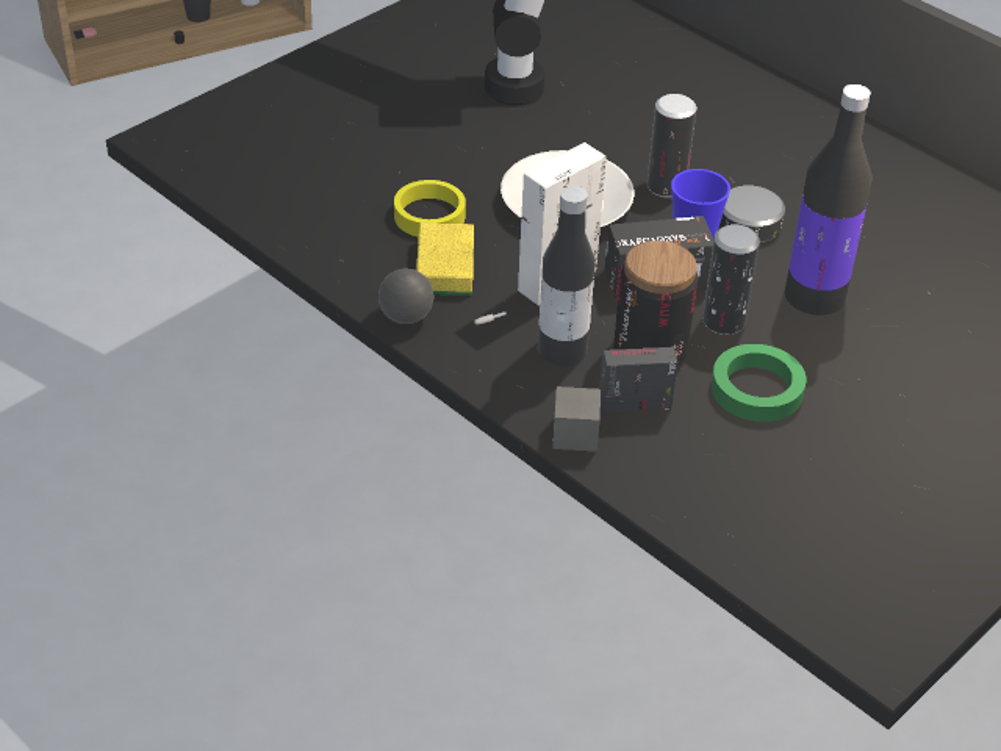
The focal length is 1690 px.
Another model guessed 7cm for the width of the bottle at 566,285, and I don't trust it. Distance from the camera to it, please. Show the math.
True size ≈ 5.9 cm
Edge pixels: (541, 274), (593, 278)
Size in the image = √((593 - 541)² + (278 - 274)²) = 52 px
Distance from the camera = focal length × true size / size in the image = 1690 × 5.9 / 52 = 191.8 cm
